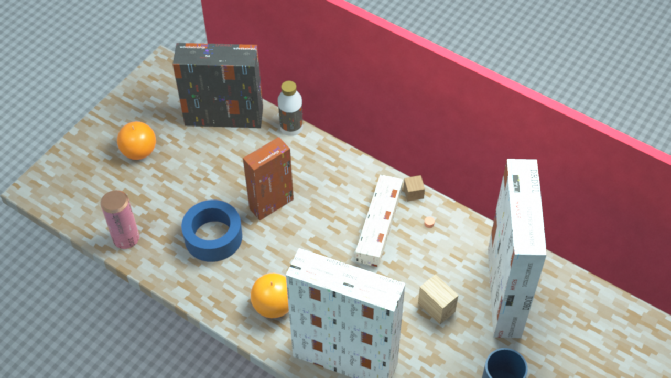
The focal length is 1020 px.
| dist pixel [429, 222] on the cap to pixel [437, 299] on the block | 0.21 m |
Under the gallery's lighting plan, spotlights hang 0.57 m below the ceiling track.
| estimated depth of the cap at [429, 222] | 2.04 m |
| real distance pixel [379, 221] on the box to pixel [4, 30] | 1.85 m |
